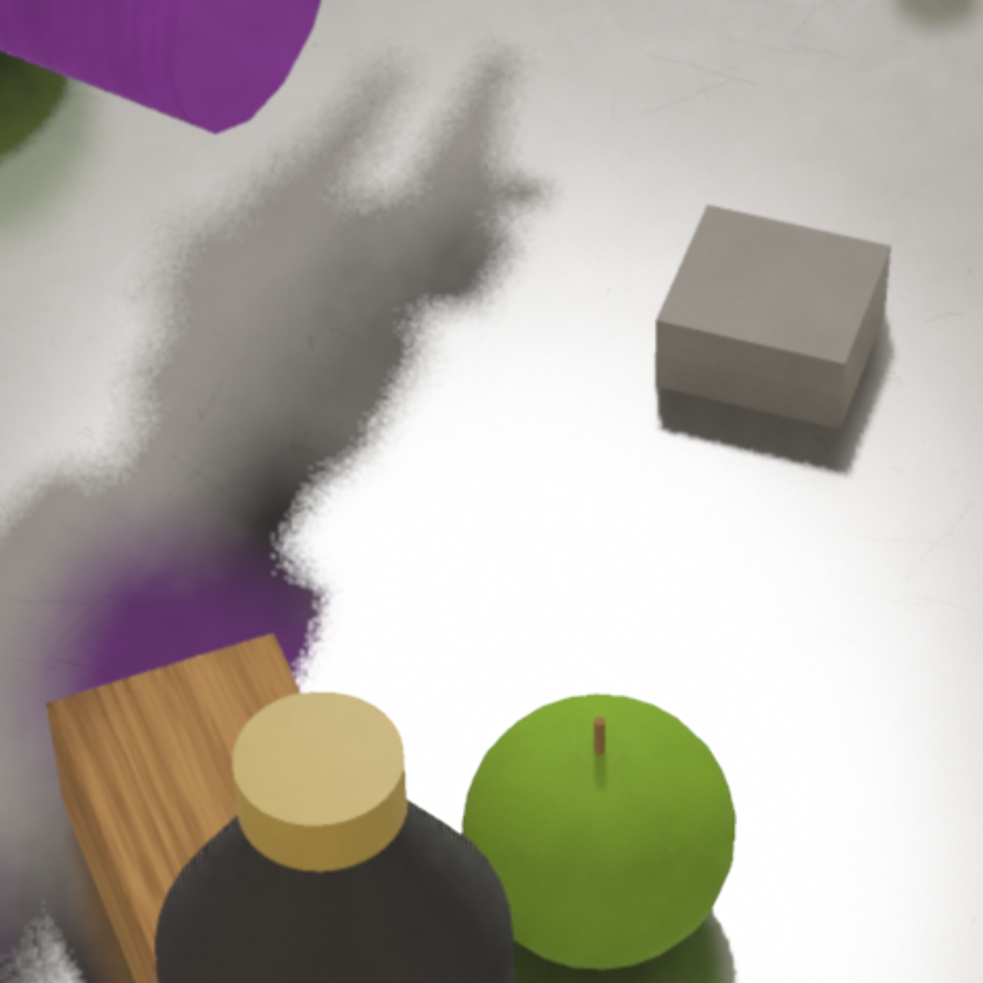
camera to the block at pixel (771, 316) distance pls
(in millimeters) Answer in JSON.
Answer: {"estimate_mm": 933}
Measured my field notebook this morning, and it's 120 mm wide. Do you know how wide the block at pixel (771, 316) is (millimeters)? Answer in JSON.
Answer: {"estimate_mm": 54}
